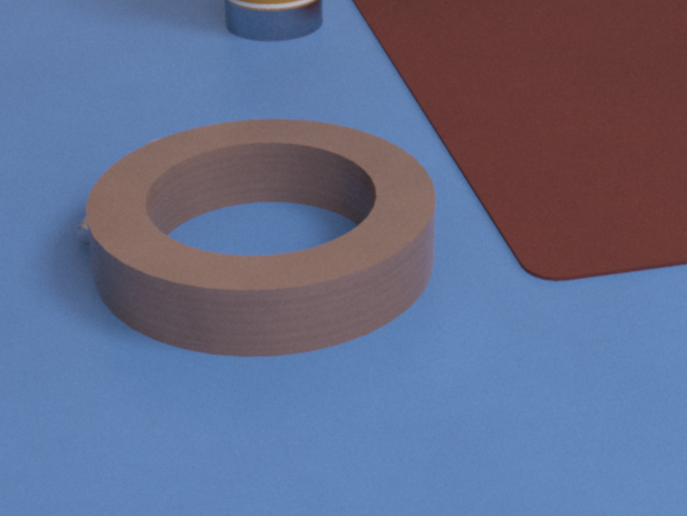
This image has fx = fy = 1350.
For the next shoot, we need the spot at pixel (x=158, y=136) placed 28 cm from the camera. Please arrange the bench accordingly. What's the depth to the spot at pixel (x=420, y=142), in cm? 53 cm
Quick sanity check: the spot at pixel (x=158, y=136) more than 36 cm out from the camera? Yes
